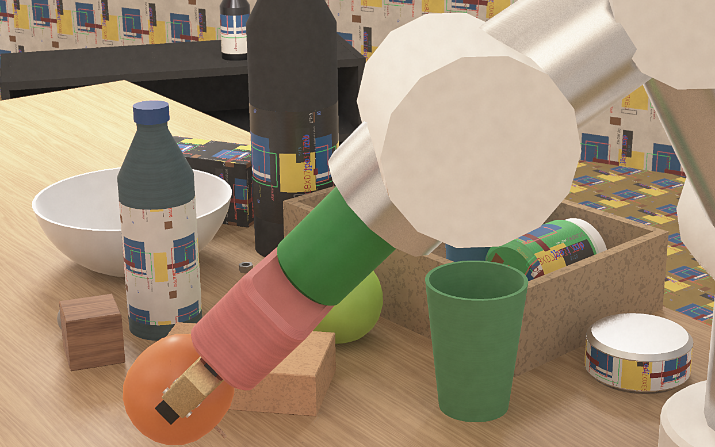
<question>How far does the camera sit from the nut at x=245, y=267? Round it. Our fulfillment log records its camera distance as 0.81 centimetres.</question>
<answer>Roughly 124 centimetres. The 0.81 centimetres figure must have the wrong number or unit.</answer>
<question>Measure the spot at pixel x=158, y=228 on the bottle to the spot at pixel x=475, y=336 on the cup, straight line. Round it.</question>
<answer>~30 centimetres.</answer>
